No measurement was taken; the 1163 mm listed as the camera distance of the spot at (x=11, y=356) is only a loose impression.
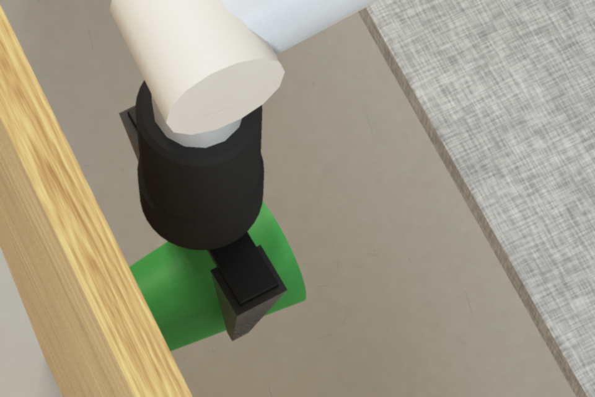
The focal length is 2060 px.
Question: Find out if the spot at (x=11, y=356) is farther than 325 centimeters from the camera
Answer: No

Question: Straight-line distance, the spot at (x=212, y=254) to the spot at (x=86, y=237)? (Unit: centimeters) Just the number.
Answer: 30.3

